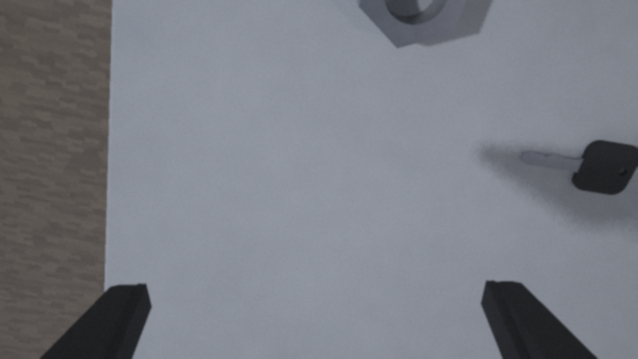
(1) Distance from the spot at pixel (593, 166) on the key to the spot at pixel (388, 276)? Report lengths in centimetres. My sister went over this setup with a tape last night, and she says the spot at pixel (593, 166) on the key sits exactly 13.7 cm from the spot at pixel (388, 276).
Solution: 13.7 cm.
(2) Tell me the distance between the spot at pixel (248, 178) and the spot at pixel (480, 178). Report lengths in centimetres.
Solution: 13.5 cm.
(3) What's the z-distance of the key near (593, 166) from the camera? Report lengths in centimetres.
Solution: 27.9 cm.
